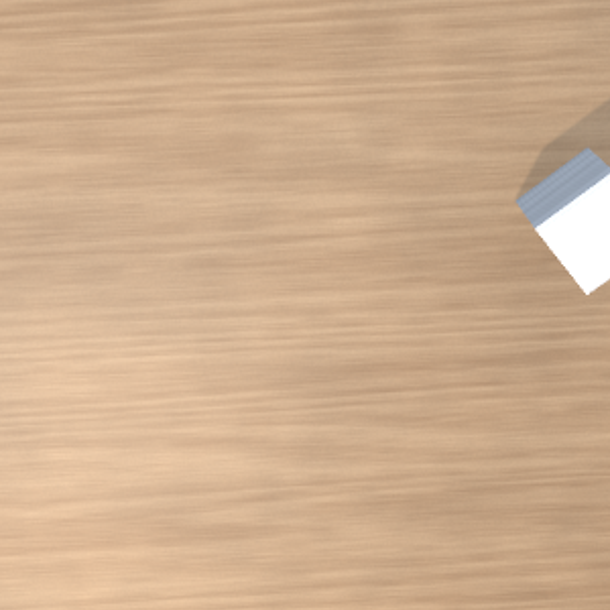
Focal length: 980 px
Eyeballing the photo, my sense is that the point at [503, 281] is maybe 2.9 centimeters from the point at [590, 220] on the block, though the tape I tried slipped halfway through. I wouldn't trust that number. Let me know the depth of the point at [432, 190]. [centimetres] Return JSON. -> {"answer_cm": 26.2}
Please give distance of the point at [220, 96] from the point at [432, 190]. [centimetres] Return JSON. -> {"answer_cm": 6.2}
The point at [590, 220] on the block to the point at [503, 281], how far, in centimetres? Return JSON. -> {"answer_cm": 3.9}
